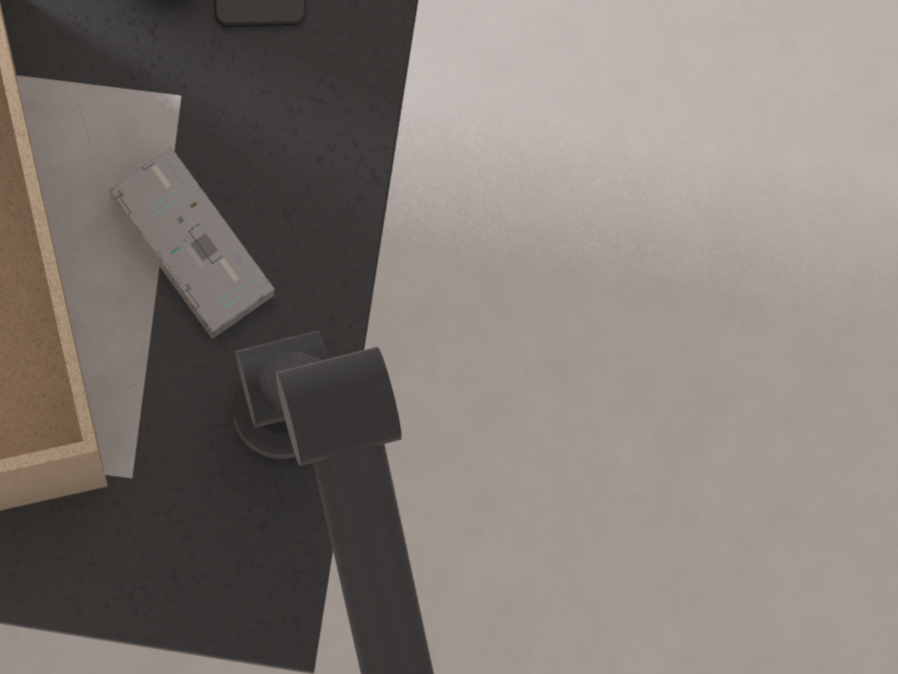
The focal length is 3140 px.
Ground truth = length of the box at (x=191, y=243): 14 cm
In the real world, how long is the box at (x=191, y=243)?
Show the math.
True size = 14.0 cm (given)
So the length is 14.0 cm.
